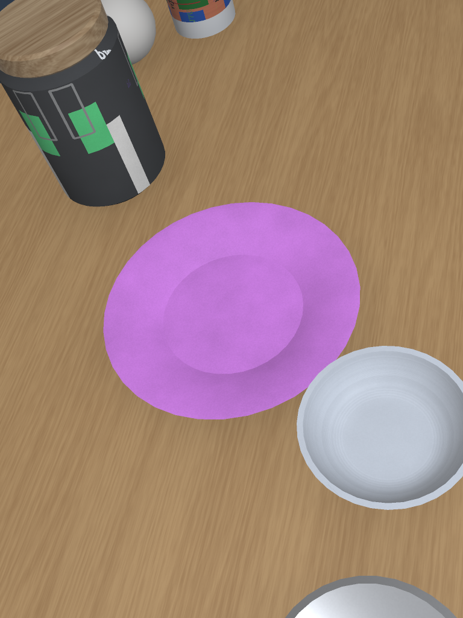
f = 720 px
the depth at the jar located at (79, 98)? I'd estimate 41.5 centimeters.
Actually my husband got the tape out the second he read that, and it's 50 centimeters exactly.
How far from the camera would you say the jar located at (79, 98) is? 50 centimeters, as you mentioned.
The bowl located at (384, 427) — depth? 42.6 centimeters from the camera.
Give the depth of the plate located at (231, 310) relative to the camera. The camera is 49.9 centimeters from the plate located at (231, 310).
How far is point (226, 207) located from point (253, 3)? I get 28.7 centimeters.
